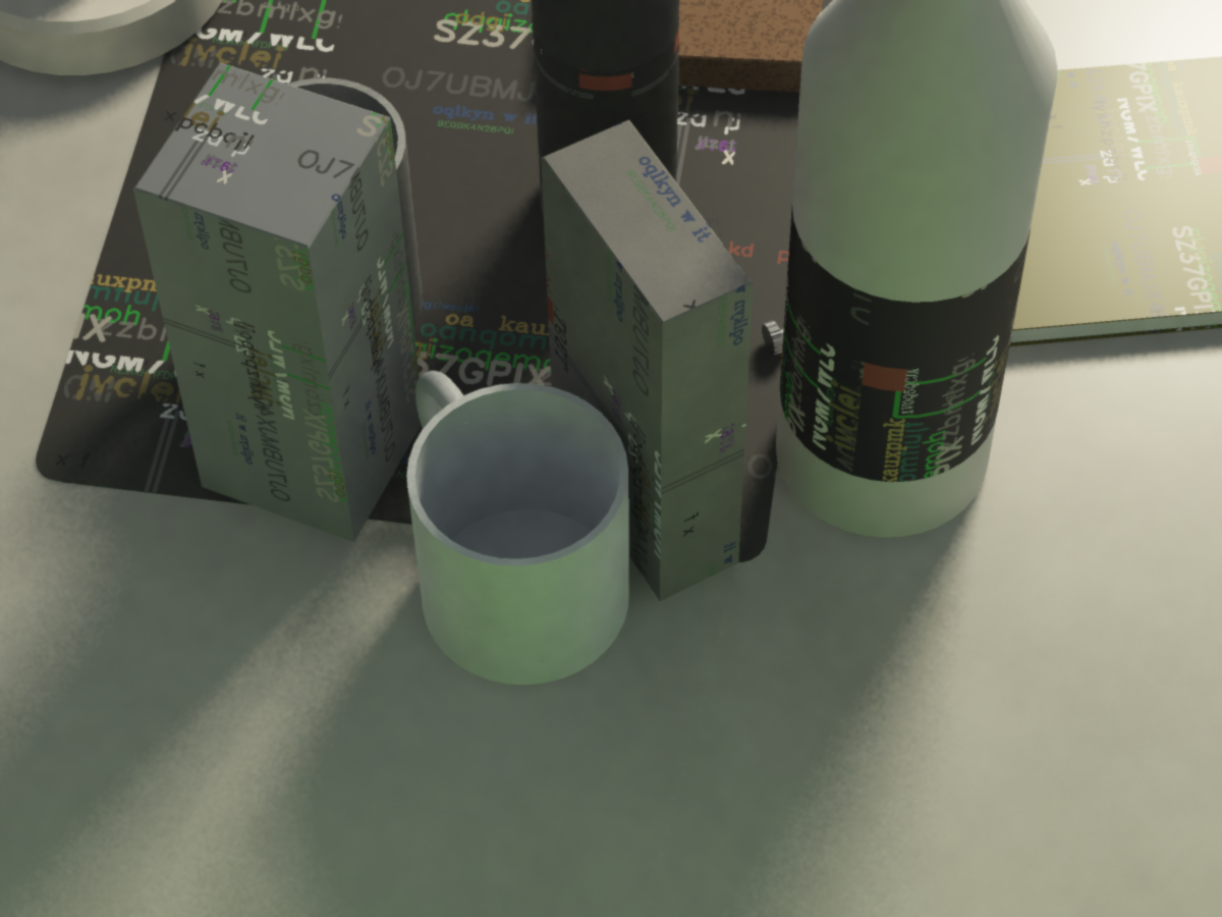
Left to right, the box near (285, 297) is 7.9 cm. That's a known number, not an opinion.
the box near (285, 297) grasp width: 7.9 cm.
